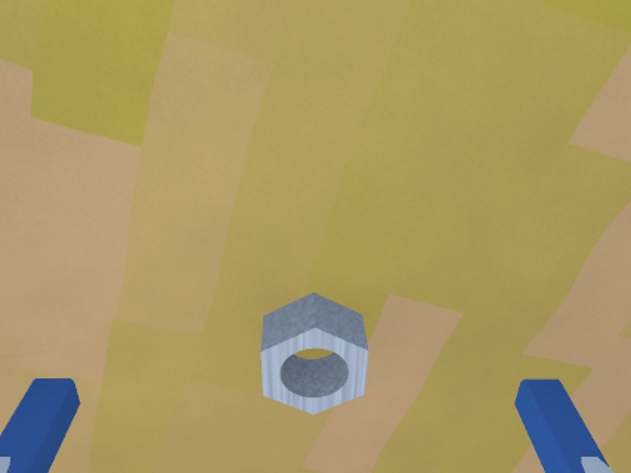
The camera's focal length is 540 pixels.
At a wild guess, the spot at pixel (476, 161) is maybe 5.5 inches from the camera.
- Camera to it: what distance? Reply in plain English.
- 4.6 inches, roughly.
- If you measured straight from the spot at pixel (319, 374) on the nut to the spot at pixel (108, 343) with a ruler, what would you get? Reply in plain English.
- The distance is about 2.2 inches.
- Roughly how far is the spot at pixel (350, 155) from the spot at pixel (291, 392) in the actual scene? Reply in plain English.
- 2.4 inches
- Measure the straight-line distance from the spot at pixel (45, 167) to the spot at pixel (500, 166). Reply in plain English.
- It comes to 3.9 inches.
